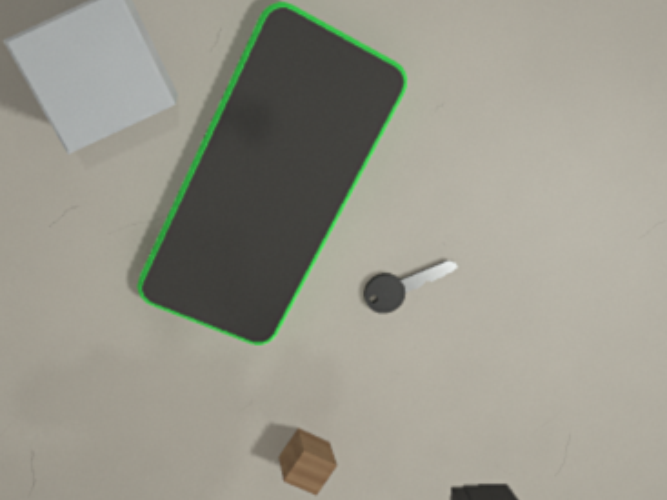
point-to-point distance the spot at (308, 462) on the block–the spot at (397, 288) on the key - 94 mm
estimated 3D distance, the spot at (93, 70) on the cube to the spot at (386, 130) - 128 mm
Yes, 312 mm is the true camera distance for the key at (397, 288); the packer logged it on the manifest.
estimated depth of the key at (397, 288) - 312 mm
